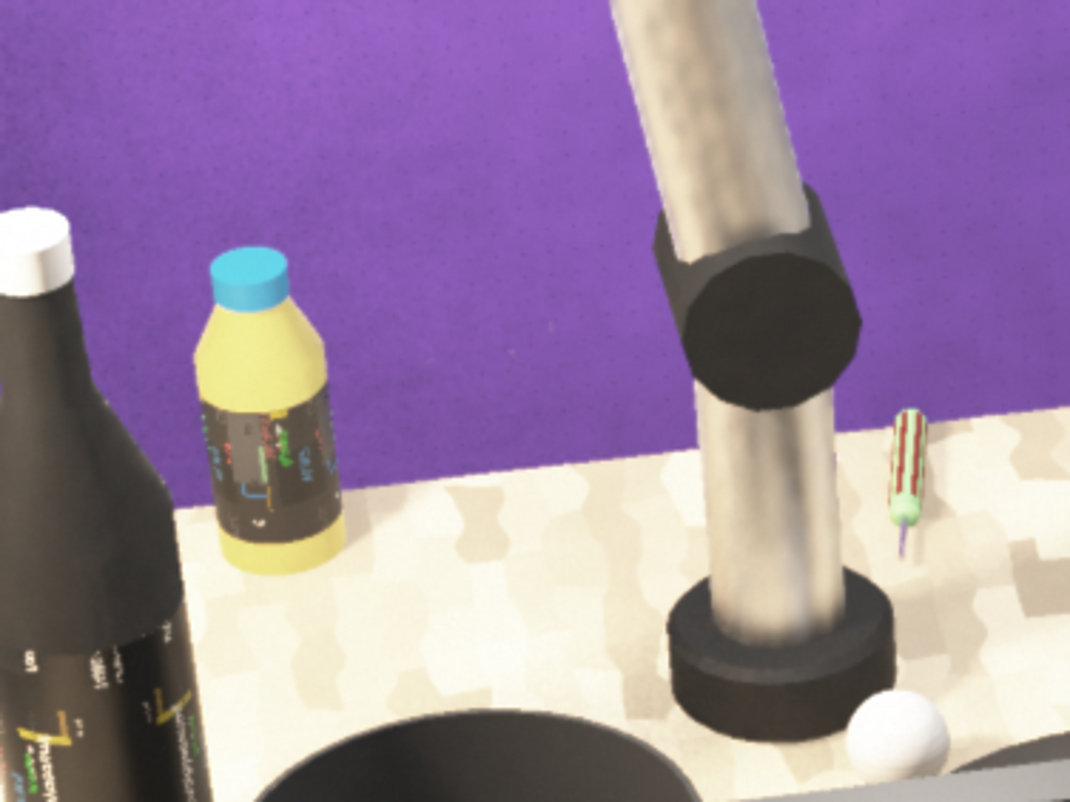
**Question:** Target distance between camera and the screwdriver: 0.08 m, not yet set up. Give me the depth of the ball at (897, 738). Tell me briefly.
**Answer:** That's 2.33 m.

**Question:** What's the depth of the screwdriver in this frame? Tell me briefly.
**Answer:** Estimated at 2.52 m.

